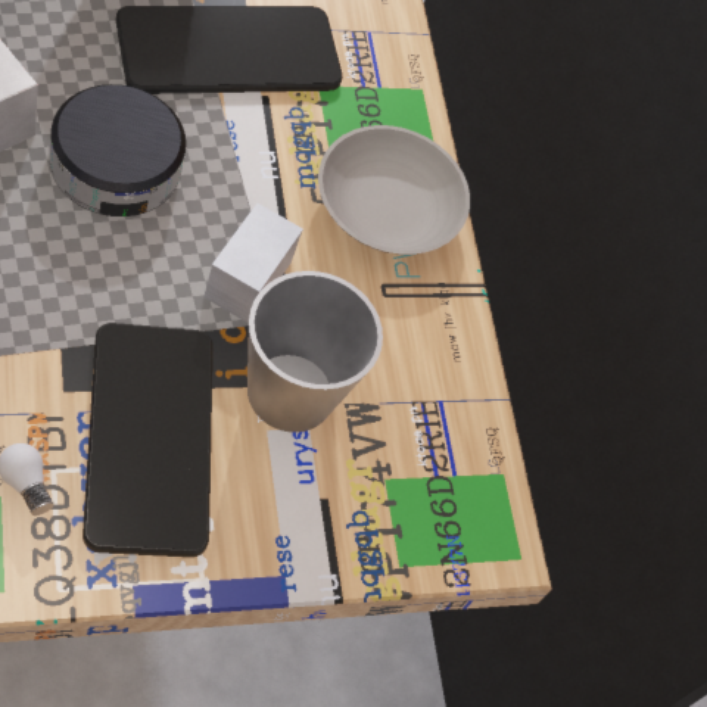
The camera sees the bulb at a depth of 79.4 cm.
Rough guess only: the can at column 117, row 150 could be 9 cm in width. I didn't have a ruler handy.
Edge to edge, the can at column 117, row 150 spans 8.3 cm.
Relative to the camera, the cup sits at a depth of 88.4 cm.
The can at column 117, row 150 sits 89.7 cm from the camera.
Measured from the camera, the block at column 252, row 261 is 87.6 cm away.
